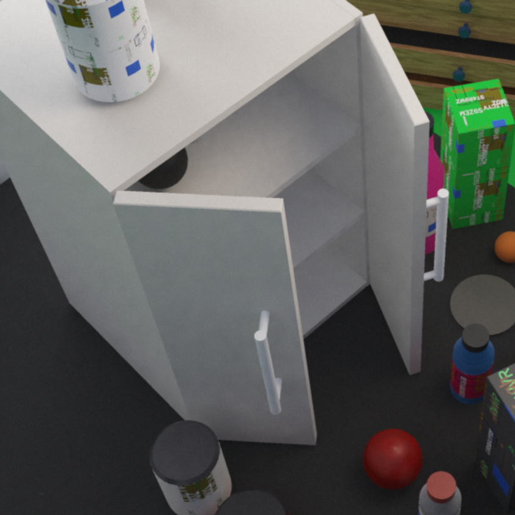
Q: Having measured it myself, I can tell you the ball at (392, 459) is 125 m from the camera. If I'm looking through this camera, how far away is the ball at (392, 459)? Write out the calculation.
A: 125 m can't be right, so I'll go by the picture.
Actual span ≈ 6.5 cm
Edge pixels: (363, 459), (422, 459)
Span in pixels = 422 − 363 = 59 px
Focal length ≈ 1130 px
Depth = focal length × actual span ÷ span in pixels = 1130 × 6.5 ÷ 59 = 124.5 cm
